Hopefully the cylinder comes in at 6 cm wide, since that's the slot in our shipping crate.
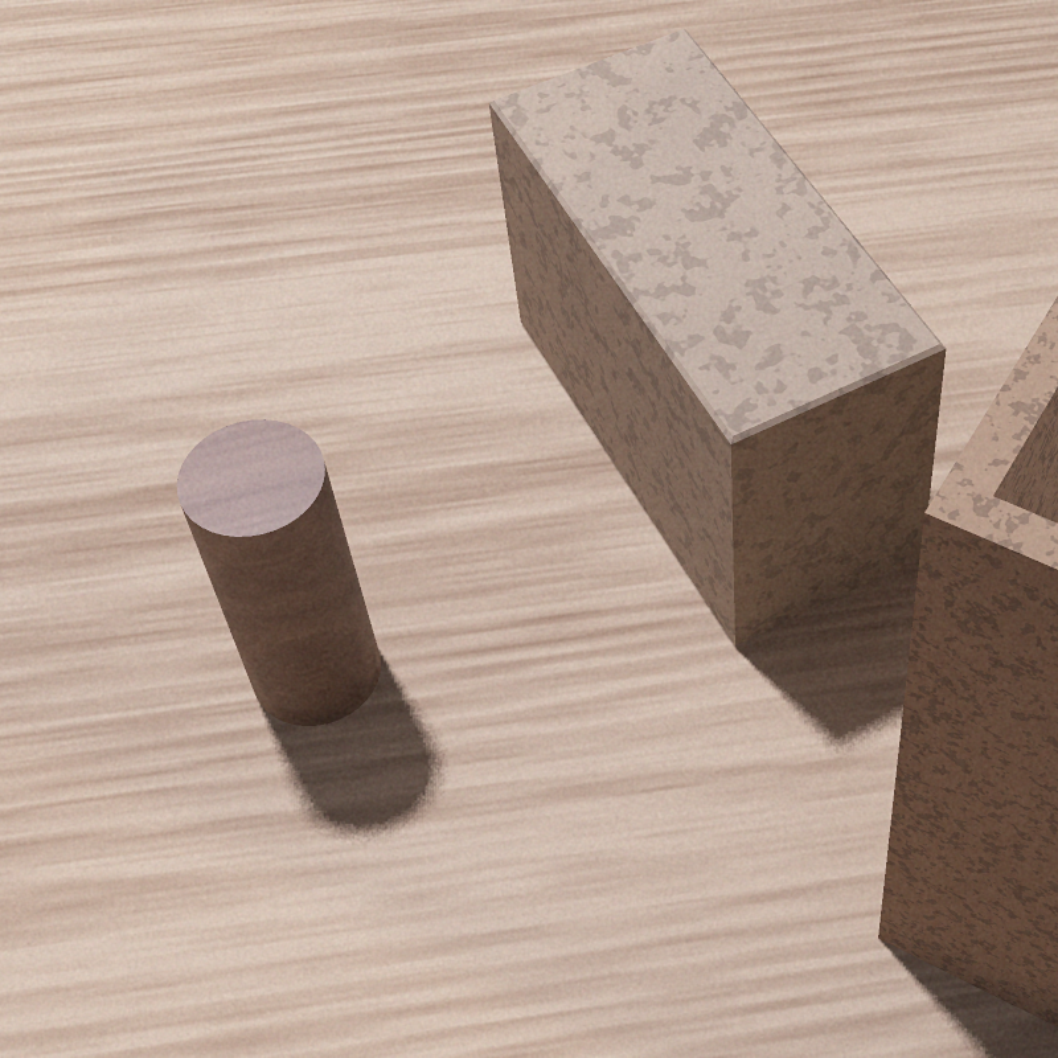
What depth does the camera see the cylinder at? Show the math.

True span: about 2.2 cm
Opposite edges: (216, 595), (349, 550)
Apparent span = sqrt((349 - 216)^2 + (595 - 550)^2) = 140 px
Focal length: about 2030 px
Depth = focal length * true span / apparent span = 2030 * 2.2 / 140 = 31.9 cm
